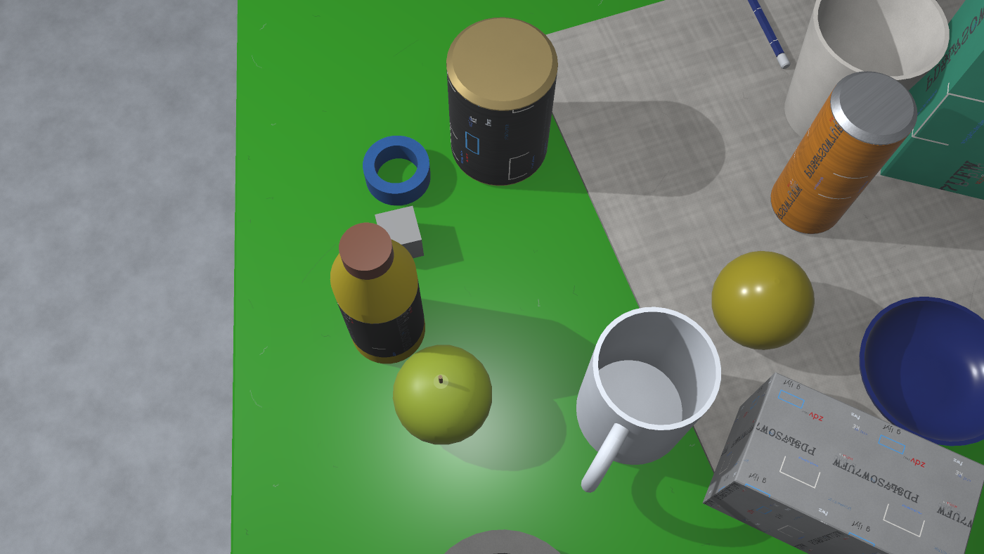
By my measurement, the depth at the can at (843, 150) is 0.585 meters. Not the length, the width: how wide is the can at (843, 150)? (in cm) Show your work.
Depth: about 58.5 cm (given)
Edges: (809, 127), (872, 178)
Size in the image = sqrt((872 - 809)^2 + (178 - 127)^2) = 81 px
Focal length: about 910 px
True size = depth * size in the image / focal length = 58.5 * 81 / 910 = 5.2 cm
